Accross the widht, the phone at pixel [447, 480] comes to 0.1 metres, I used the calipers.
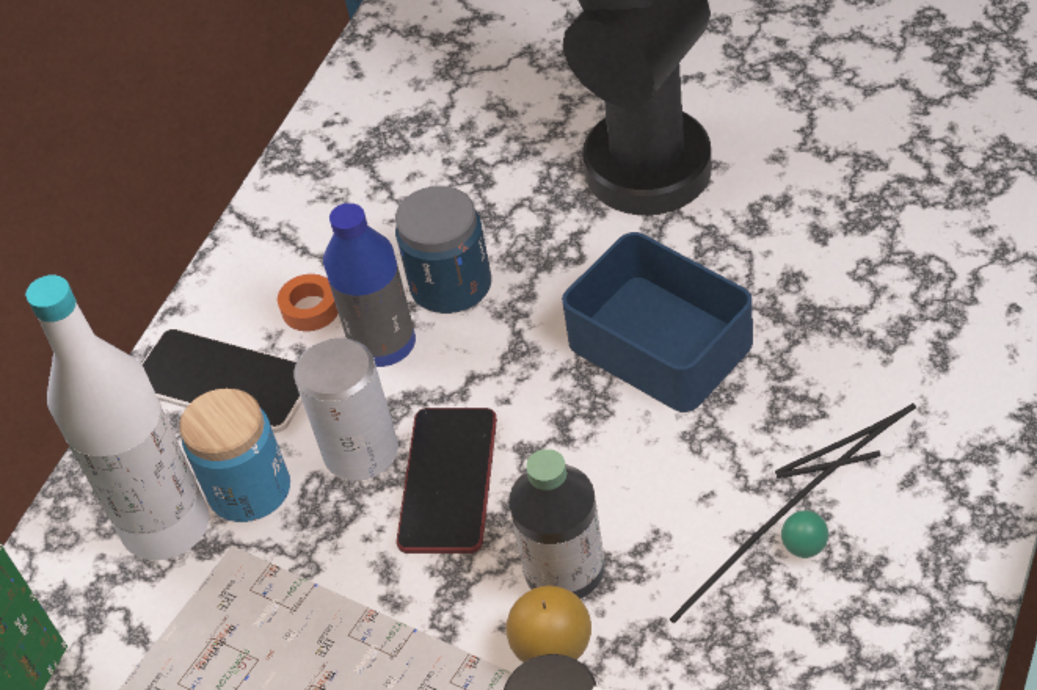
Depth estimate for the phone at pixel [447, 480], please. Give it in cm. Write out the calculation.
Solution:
Physical size = 10.0 cm (given)
Edges: (407, 476), (488, 485)
Size in the image = √((488 − 407)² + (485 − 476)²) = 81 px
Focal length ≈ 1790 px
Distance from the camera = focal length × physical size ÷ size in the image = 1790 × 10.0 ÷ 81 = 221.0 cm
